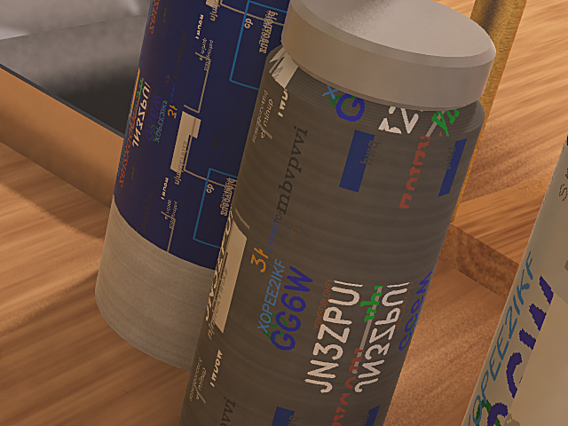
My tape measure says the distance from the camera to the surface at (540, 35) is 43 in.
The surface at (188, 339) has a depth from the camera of 20.9 in.
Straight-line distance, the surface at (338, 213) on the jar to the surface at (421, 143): 1.4 in.
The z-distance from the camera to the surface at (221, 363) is 18 in.
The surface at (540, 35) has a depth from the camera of 43 in.
